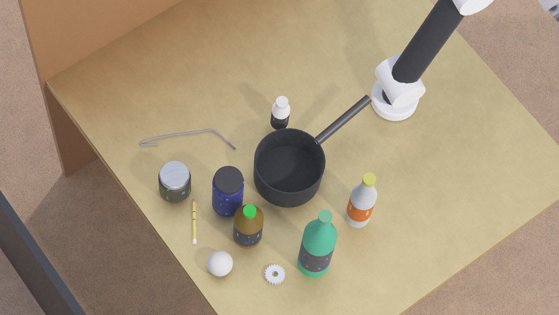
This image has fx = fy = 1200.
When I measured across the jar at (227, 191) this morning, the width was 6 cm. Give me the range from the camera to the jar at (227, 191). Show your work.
Physical size = 6.0 cm (from the question)
Edge pixels: (212, 190), (243, 192)
Apparent size = sqrt((243 - 212)**2 + (192 - 190)**2) = 31 px
Distance = focal length * physical size / apparent size = 1200 * 6.0 / 31 = 232.3 cm
